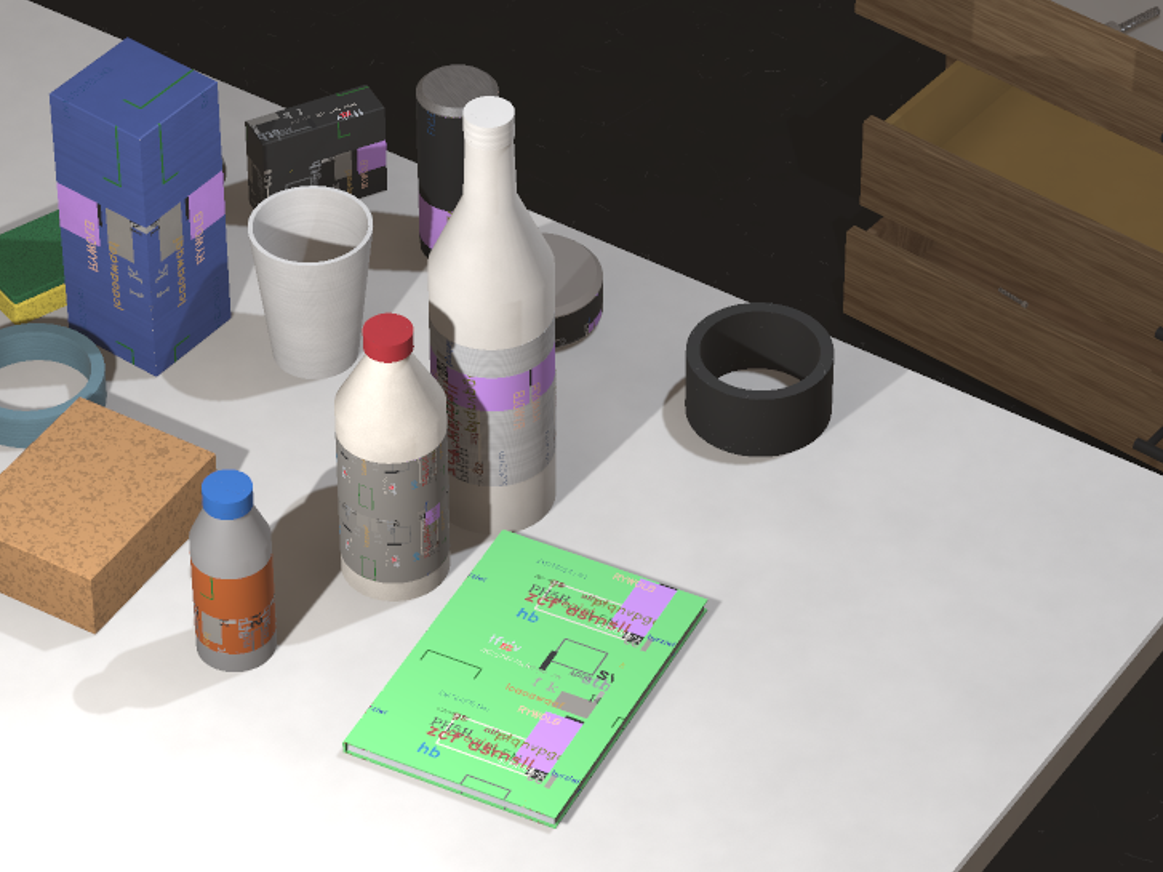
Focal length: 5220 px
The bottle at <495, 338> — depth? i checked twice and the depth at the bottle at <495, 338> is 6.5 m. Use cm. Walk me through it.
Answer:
Depth = 650.0 cm (from the question)
So the depth is 650.0 cm.
